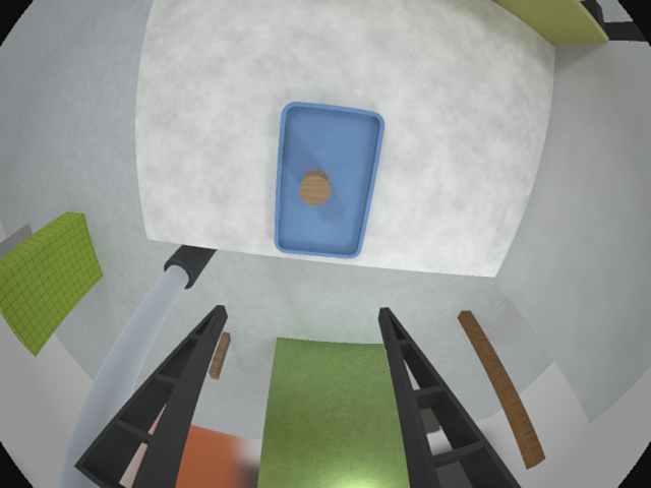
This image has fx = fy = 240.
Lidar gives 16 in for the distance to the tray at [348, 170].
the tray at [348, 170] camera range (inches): 16
